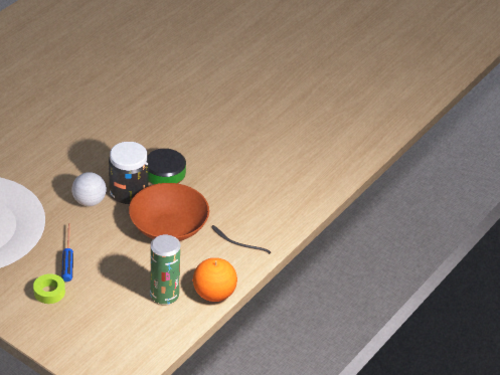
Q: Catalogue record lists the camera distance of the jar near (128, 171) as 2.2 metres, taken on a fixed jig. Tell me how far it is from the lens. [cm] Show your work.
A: Distance = 220.0 cm (as stated)
Answer: 220.0 cm
